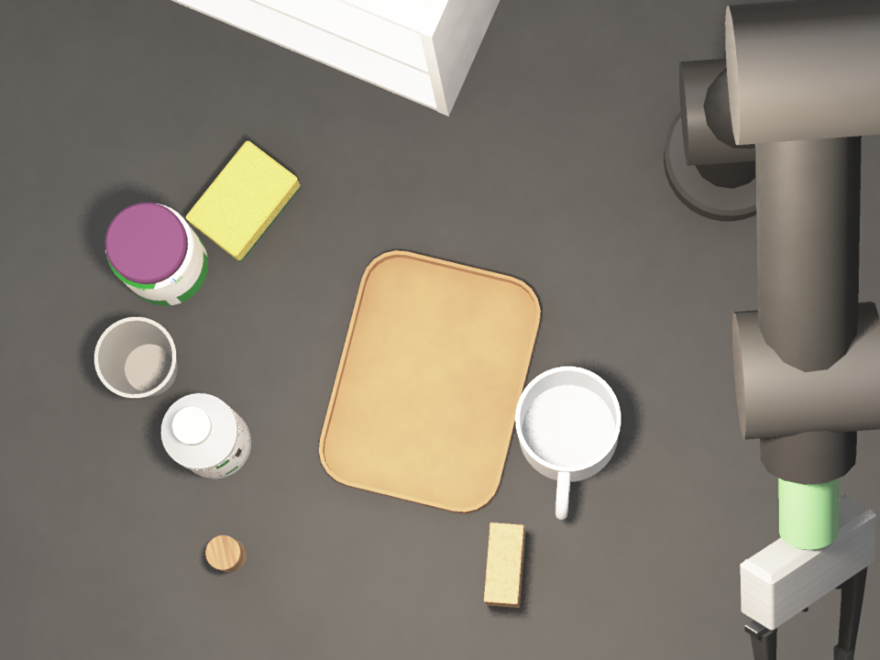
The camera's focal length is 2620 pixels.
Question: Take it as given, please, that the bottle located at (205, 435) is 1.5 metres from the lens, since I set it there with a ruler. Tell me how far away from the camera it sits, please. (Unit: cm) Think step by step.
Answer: Distance = 150.0 cm (your figure)
Answer: 150.0 cm
